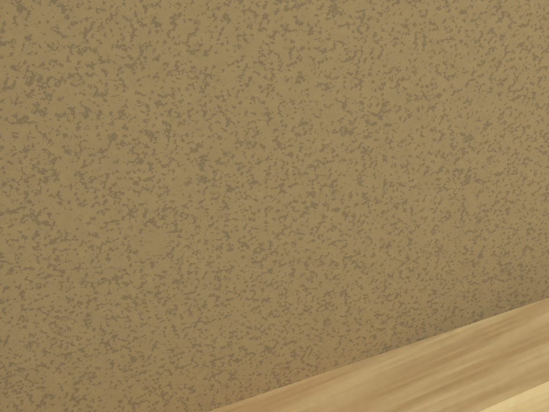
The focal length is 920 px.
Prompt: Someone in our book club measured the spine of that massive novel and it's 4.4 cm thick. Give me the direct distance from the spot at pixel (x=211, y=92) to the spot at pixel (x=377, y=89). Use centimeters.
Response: 5 cm.

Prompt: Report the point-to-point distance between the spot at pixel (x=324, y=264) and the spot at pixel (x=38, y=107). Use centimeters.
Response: 10.6 cm.

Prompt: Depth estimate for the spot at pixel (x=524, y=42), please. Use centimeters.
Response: 27.5 cm.

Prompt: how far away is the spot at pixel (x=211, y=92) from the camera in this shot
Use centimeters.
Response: 24.7 cm.

